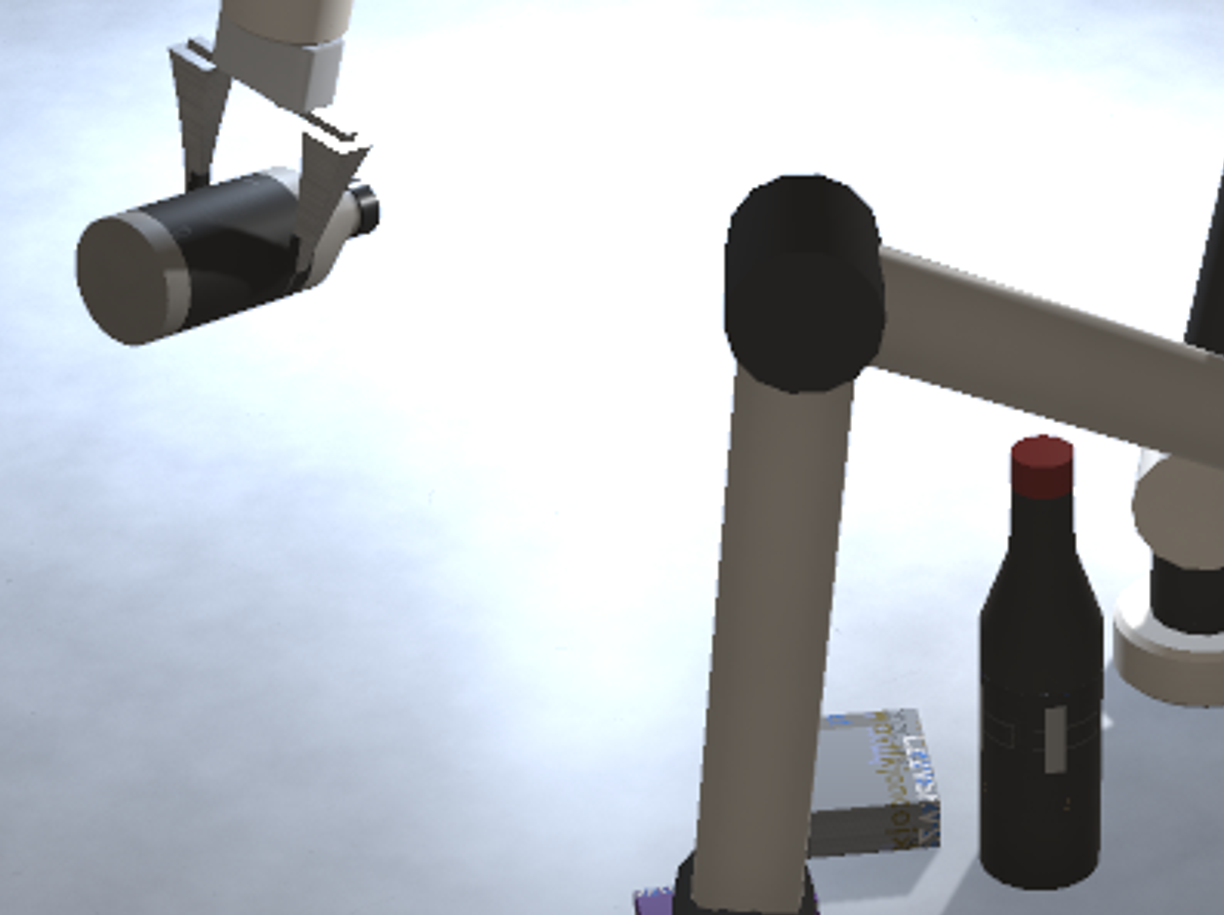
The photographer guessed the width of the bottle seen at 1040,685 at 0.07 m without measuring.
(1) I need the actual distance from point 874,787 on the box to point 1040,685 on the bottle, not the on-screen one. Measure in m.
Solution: Approx. 0.13 m
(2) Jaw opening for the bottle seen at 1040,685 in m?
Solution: Approx. 0.06 m
